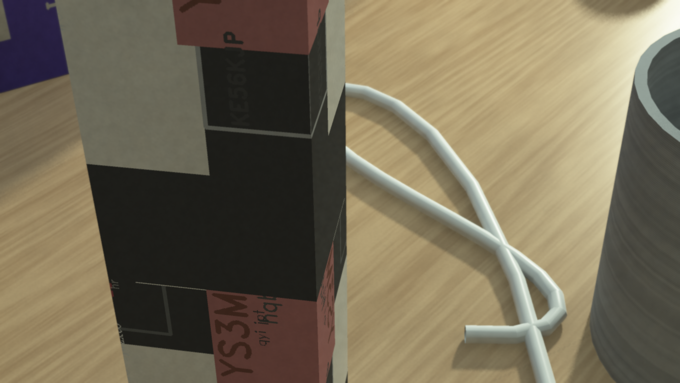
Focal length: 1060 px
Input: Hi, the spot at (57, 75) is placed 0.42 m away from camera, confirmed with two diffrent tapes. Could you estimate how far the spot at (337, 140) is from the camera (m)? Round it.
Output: 0.23 m
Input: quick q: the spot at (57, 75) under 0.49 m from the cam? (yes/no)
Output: yes
